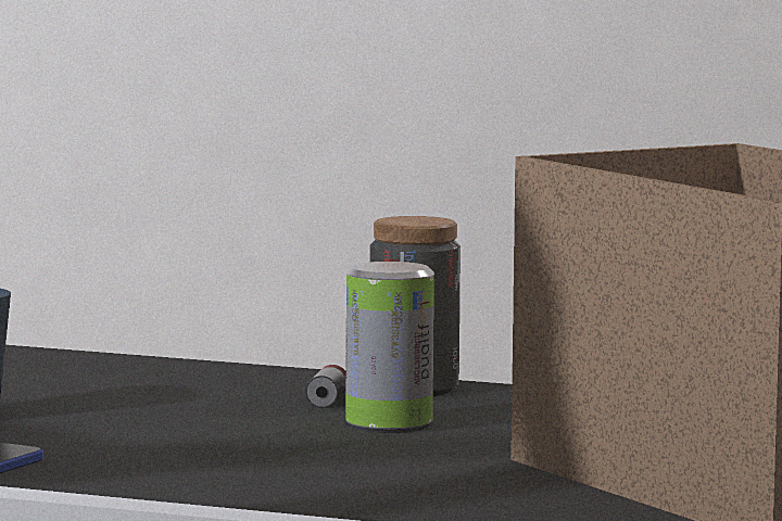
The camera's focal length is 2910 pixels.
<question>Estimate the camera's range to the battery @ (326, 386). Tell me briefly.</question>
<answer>The camera is 7.5 feet from the battery @ (326, 386).</answer>
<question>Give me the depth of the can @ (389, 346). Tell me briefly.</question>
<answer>I'd estimate 7.1 feet.</answer>
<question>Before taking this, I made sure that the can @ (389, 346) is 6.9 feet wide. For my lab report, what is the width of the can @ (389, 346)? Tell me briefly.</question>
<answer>I think there's been a mix-up: it looks like 0.2 feet, not 6.9 feet.</answer>
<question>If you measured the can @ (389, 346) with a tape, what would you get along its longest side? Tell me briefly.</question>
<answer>My estimate is 0.4 feet.</answer>
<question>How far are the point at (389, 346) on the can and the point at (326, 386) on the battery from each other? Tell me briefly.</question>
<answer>My estimate is 0.4 feet.</answer>
